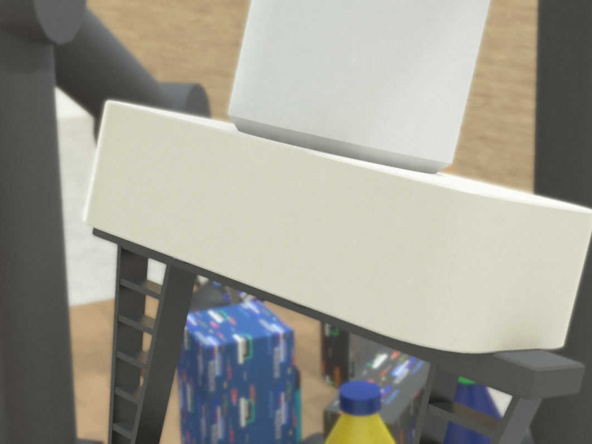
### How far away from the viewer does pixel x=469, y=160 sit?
153 inches.

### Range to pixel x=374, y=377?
Depth: 35.4 inches.

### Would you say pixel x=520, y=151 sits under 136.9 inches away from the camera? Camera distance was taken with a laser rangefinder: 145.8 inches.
No

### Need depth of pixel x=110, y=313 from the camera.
It's 56.2 inches away.

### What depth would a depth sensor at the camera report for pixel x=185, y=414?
It's 35.2 inches away.

